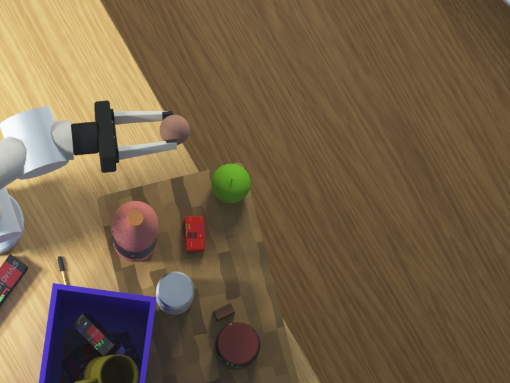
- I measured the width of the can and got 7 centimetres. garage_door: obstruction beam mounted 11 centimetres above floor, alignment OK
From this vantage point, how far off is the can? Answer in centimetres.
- 491 centimetres
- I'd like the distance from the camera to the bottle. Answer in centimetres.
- 477 centimetres
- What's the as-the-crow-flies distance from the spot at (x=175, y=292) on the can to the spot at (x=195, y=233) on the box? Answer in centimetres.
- 15 centimetres
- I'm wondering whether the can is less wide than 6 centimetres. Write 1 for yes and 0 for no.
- 0
